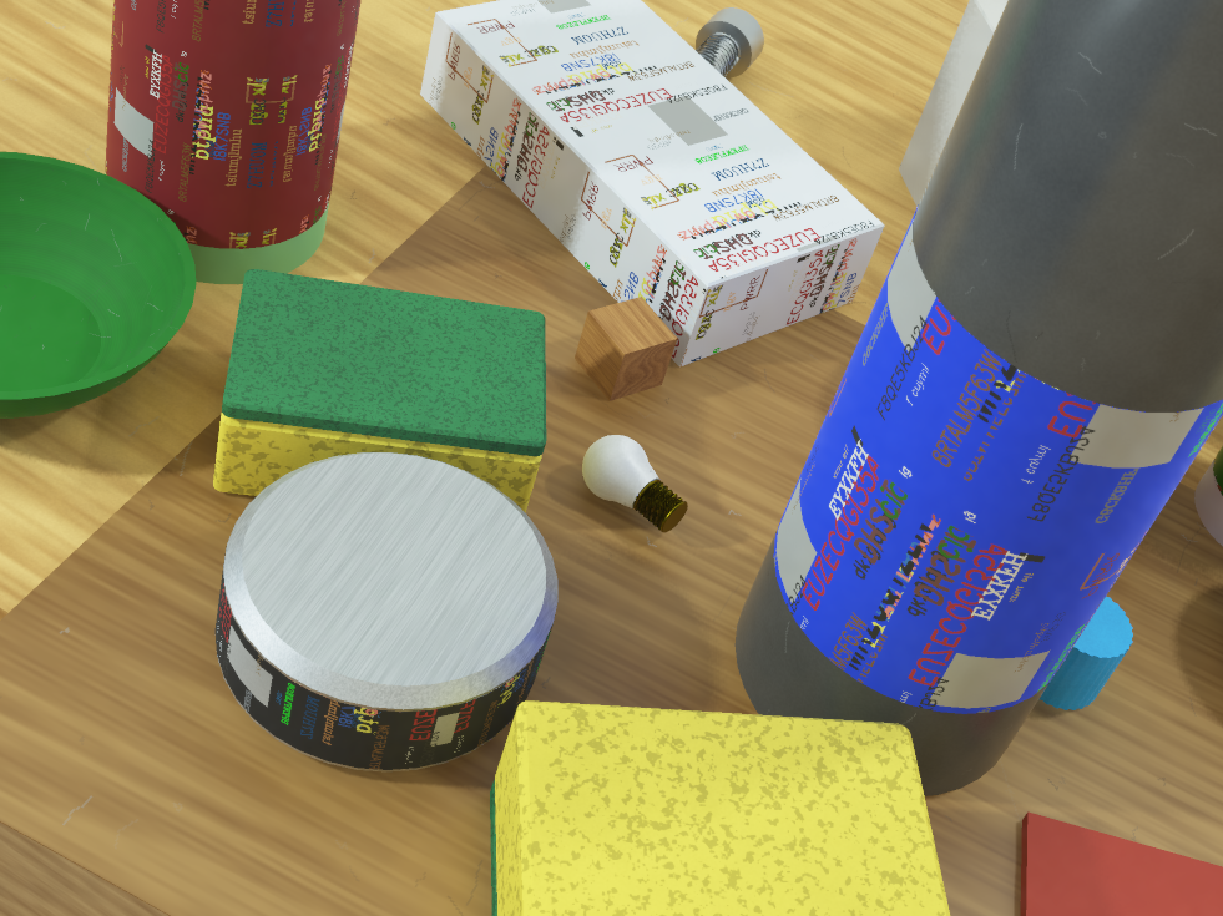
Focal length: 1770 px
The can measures 3.2 inches across.
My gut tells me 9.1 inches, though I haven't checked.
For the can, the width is 3.2 inches.
